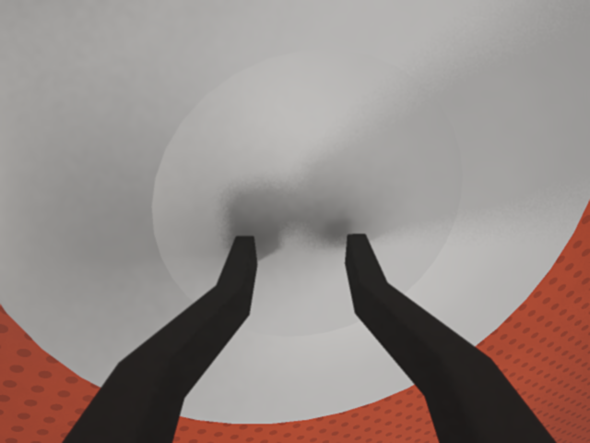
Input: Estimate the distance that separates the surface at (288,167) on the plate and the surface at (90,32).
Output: 6.3 centimeters
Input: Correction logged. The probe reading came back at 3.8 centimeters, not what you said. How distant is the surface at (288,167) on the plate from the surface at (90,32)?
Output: 3.8 centimeters
